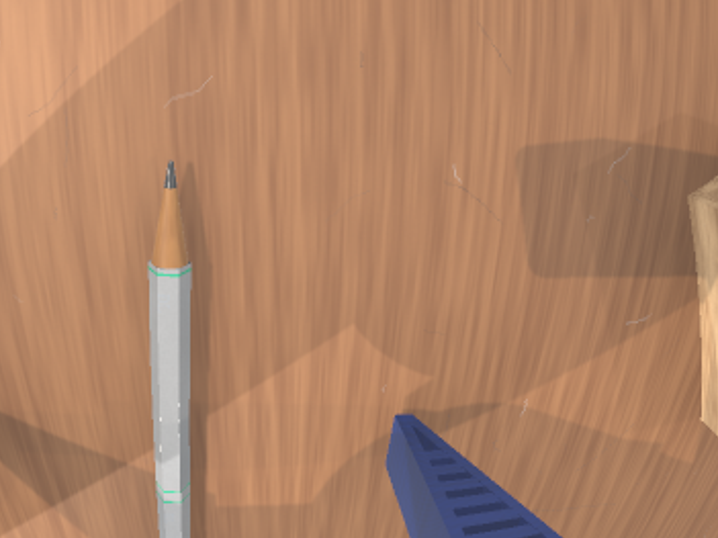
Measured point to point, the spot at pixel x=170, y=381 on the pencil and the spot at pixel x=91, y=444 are 3.4 cm apart.
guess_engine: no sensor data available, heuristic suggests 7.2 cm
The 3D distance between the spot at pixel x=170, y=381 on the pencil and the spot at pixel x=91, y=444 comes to 3.4 cm.
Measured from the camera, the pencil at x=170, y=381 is 10.8 cm away.
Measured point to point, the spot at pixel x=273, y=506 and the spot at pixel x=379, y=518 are 3.1 cm apart.
